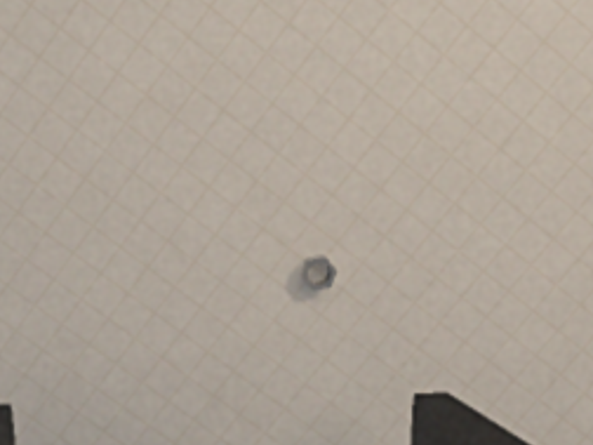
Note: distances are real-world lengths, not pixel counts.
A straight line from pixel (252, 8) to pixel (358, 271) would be 8.6cm long.
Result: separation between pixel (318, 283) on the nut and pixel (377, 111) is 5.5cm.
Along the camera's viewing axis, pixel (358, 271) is 20.1cm out.
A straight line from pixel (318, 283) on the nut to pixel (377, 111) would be 5.5cm long.
